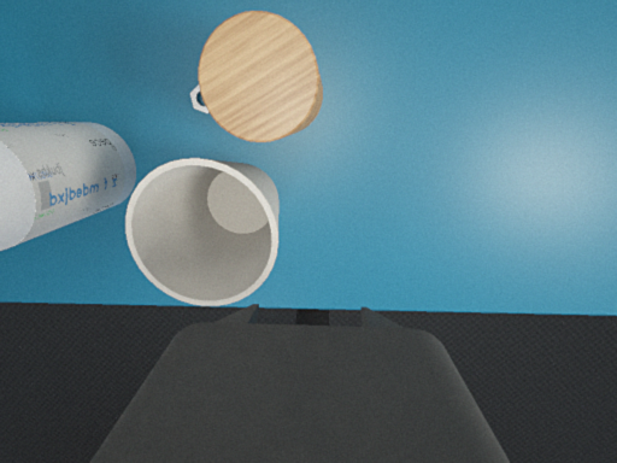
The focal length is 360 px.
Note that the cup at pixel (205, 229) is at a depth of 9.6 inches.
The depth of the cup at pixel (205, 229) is 9.6 inches.
